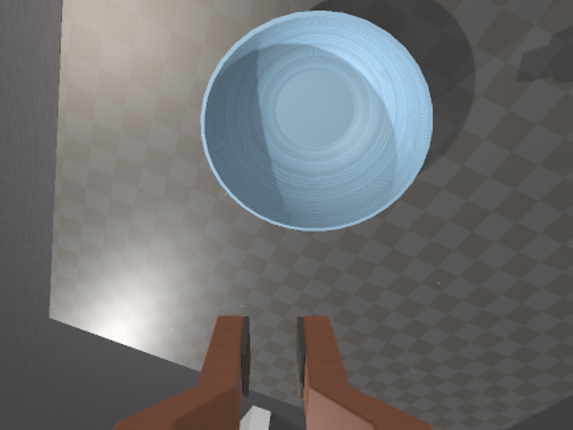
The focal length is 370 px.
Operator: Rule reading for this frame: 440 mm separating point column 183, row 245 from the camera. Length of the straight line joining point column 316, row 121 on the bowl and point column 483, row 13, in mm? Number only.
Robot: 141
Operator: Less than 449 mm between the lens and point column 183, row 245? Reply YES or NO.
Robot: YES
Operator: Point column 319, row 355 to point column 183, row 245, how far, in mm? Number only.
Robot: 363
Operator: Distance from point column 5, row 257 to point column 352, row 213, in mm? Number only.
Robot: 1742
